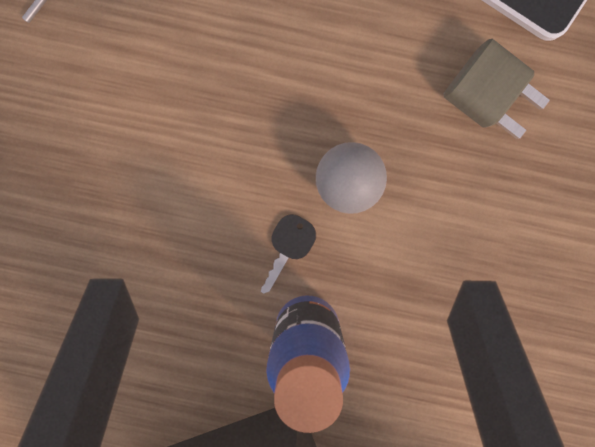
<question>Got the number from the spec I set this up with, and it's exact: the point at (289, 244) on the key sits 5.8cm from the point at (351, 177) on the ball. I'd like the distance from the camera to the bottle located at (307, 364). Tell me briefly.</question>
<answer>16.8cm.</answer>
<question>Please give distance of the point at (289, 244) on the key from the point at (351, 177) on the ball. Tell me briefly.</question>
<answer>I get 5.8cm.</answer>
